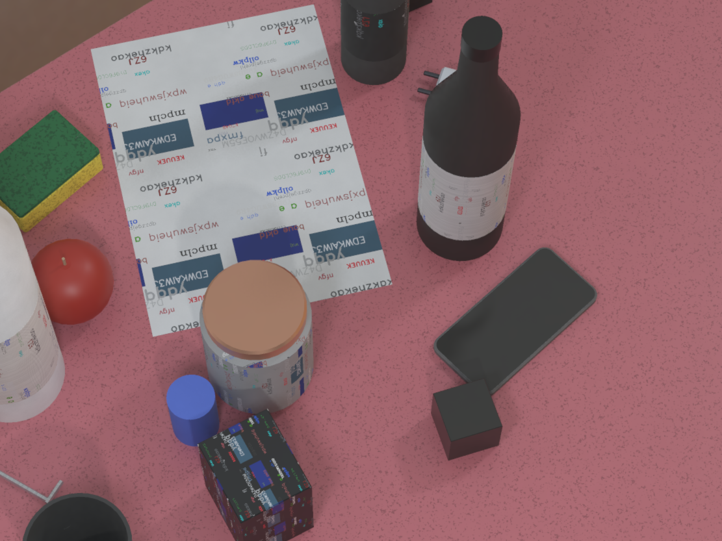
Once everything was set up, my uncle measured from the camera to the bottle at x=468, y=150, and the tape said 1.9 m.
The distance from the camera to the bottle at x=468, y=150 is 1.9 m.
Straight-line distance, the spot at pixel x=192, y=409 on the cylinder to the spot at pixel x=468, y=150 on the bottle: 0.4 m.
